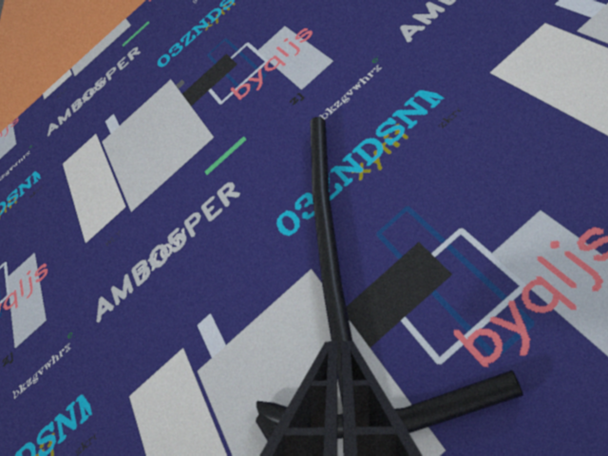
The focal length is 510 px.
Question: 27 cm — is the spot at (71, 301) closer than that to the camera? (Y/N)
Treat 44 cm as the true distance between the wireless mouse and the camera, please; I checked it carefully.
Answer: Y

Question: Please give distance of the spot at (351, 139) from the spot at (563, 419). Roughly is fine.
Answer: 11 cm

